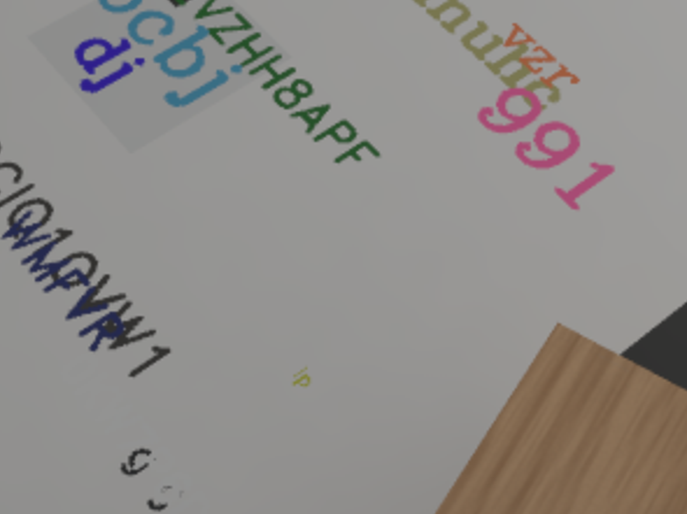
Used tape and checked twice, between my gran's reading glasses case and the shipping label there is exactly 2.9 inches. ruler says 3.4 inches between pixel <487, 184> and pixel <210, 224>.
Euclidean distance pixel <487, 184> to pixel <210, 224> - 3.4 inches.
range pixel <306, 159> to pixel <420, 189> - 1.5 inches.
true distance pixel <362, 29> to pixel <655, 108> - 4 inches.
